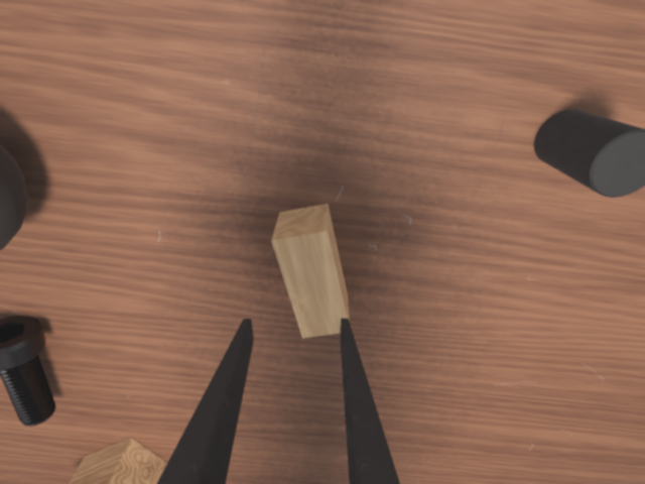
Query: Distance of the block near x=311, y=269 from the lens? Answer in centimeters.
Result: 16.1 centimeters
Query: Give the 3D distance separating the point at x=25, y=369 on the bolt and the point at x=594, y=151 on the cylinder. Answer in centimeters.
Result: 30.7 centimeters
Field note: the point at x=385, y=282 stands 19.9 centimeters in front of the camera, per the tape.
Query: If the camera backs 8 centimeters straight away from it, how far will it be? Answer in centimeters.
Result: 27.9 centimeters
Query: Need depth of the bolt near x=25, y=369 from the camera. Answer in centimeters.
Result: 21.2 centimeters
